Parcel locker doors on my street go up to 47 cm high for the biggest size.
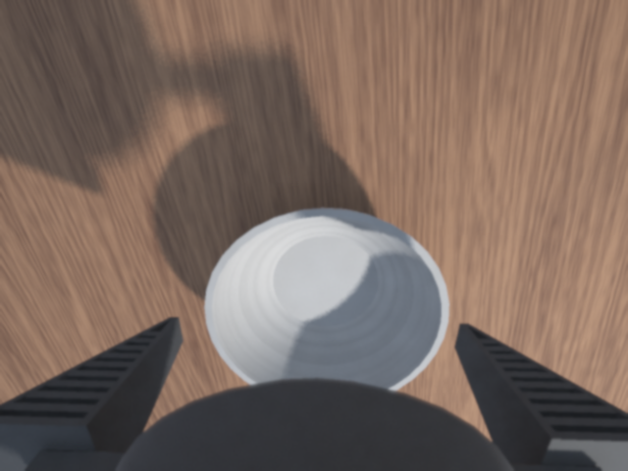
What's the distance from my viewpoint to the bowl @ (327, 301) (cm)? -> 17 cm
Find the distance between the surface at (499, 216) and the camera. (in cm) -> 16 cm
